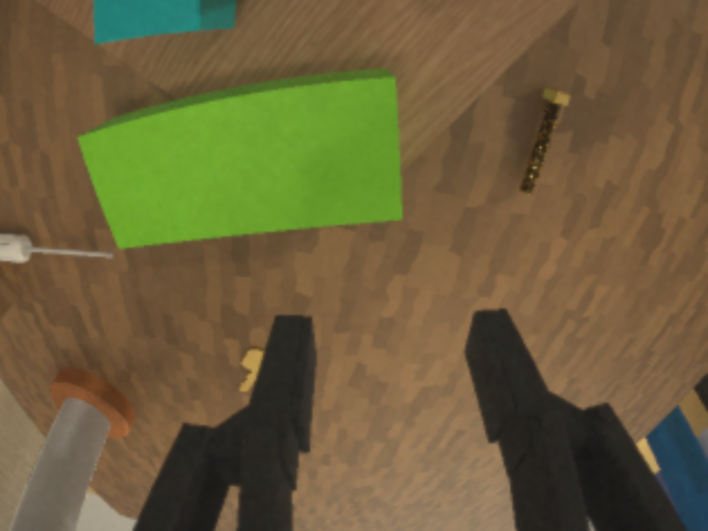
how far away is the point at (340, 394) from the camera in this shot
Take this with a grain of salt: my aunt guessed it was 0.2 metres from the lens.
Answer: About 0.279 metres.
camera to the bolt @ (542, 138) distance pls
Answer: About 0.157 metres.
